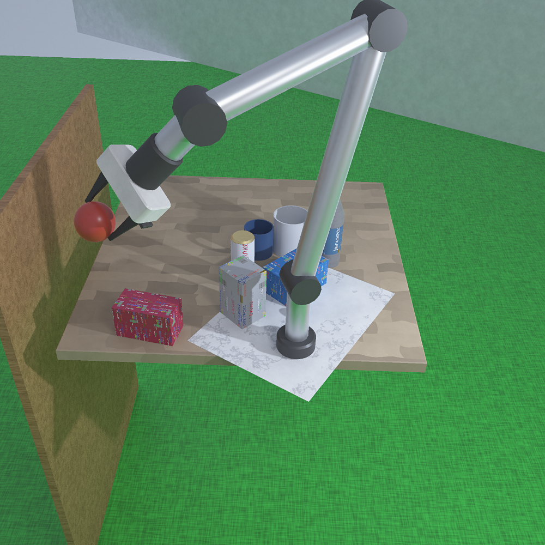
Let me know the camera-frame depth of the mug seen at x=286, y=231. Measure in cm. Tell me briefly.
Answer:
About 148.6 centimetres from the camera.
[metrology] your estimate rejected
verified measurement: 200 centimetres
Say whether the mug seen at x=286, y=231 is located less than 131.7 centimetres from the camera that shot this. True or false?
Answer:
false
